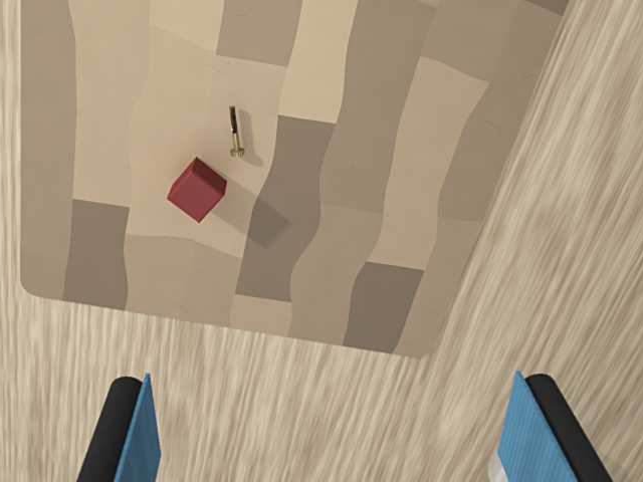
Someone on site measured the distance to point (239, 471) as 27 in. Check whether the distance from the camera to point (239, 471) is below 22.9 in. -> no
